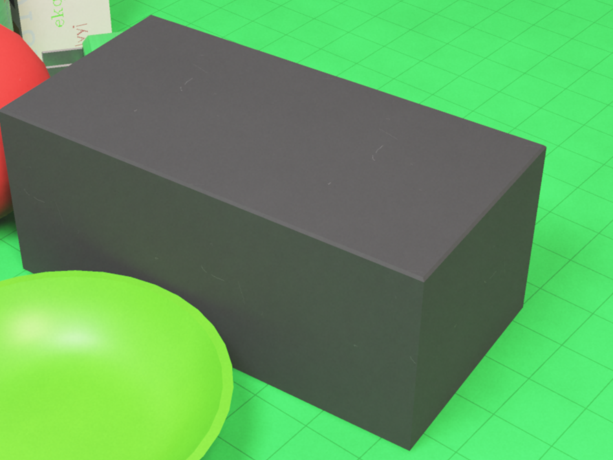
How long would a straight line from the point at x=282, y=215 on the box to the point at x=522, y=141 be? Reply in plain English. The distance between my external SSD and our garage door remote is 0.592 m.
approx 0.081 m
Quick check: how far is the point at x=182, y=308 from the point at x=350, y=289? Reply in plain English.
Around 0.063 m.
